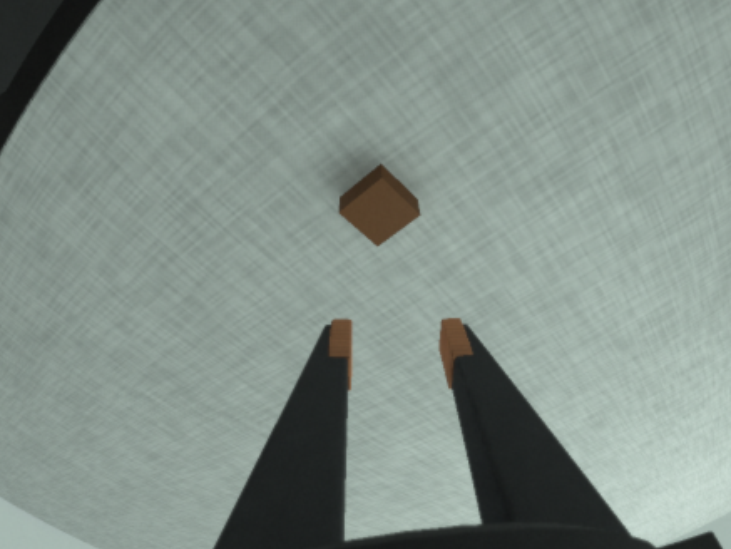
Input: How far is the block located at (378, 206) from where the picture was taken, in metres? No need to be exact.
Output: 0.23 metres.
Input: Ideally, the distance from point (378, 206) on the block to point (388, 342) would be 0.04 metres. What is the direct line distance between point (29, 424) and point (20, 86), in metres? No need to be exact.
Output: 1.04 metres.
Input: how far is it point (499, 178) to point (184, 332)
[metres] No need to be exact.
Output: 0.22 metres.
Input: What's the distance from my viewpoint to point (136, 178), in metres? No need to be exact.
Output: 0.24 metres.
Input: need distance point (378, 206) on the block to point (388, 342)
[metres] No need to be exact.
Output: 0.11 metres.
